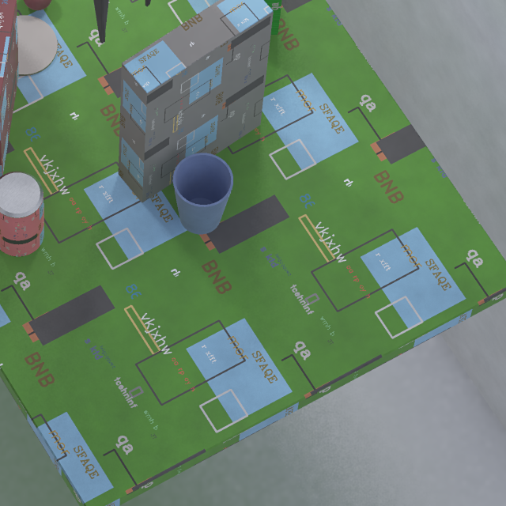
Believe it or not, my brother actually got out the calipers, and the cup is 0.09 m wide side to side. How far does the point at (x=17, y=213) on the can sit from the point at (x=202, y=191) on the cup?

I get 0.35 m.

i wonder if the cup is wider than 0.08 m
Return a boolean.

true

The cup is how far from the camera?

The depth is 5.48 m.

